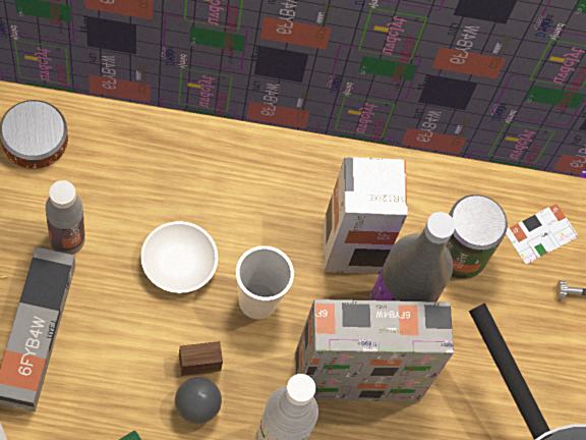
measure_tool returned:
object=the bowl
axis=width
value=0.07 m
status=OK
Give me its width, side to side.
0.07 m.
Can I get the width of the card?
Around 0.04 m.
